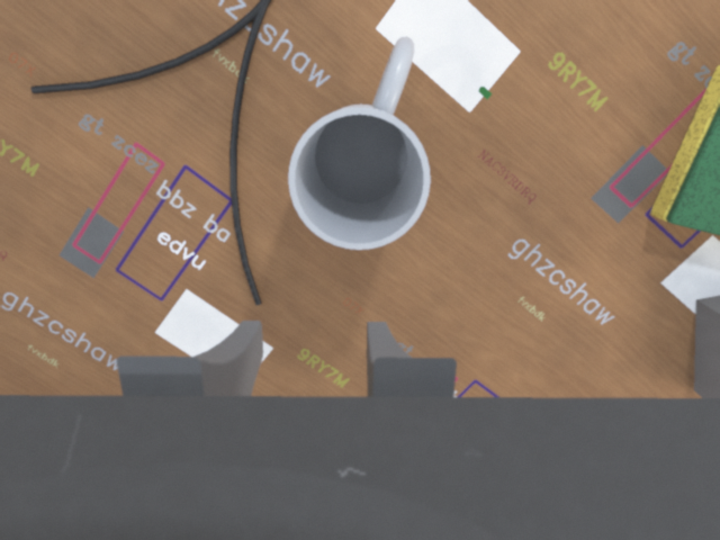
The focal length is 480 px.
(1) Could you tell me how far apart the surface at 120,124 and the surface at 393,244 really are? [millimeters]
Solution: 194 millimetres
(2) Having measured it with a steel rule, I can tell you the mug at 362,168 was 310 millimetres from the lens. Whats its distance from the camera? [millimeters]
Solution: 310 millimetres
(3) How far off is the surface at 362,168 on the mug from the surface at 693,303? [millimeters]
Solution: 257 millimetres
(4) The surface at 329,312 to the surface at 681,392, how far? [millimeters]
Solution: 279 millimetres
